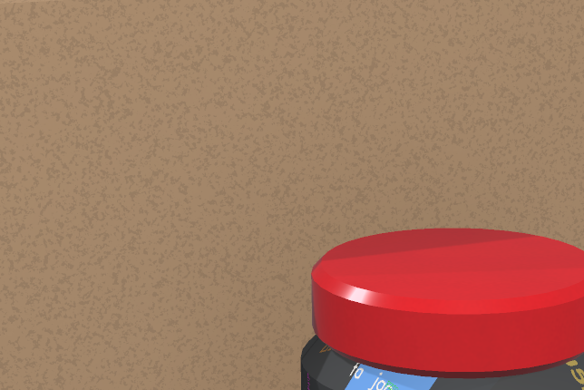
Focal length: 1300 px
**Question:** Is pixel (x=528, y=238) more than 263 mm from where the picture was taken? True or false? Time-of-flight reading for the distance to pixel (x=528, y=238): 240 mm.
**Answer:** false

